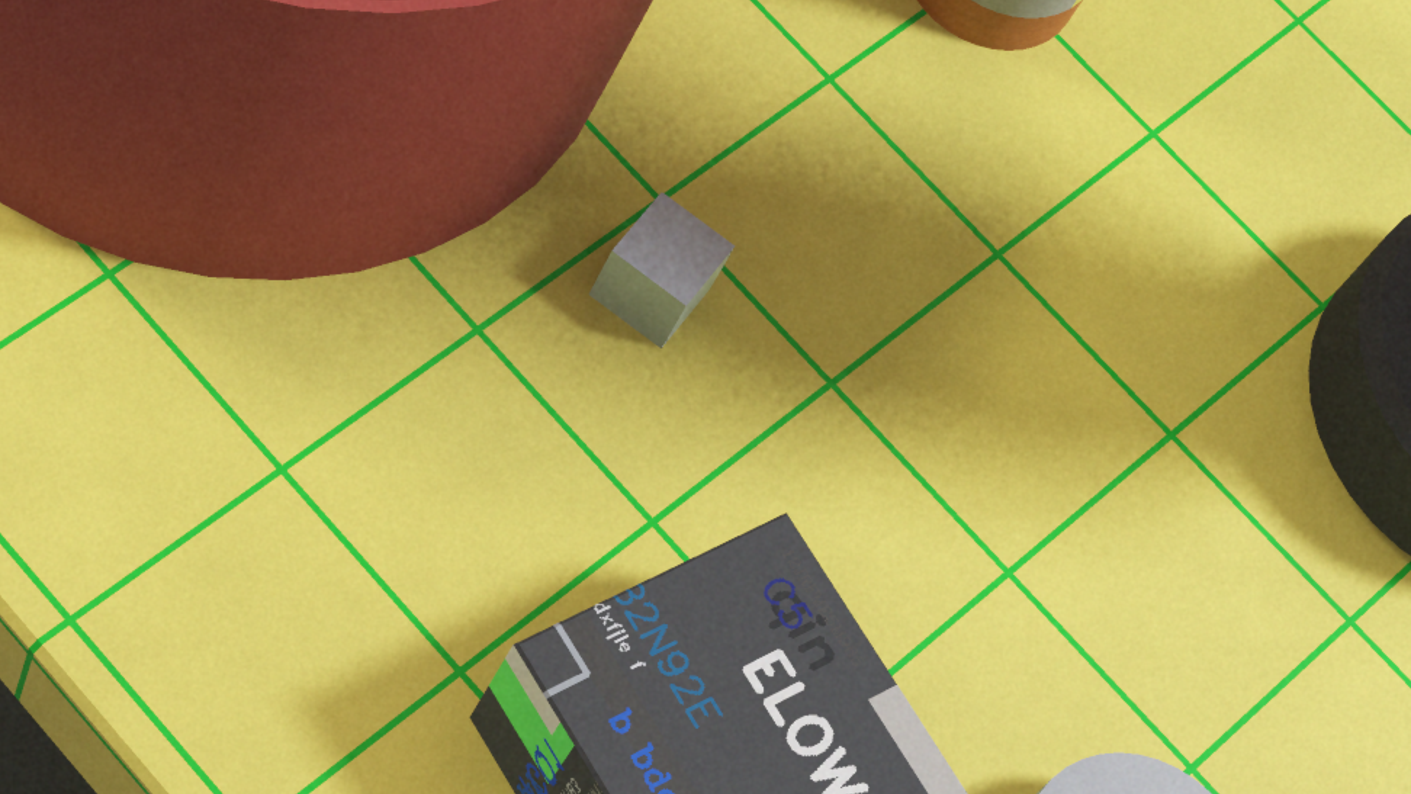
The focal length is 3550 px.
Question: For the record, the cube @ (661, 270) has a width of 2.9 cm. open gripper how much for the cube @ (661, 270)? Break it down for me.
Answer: Physical size ≈ 2.9 cm (your figure)
No estimate is needed, so the answer is 2.9 cm.
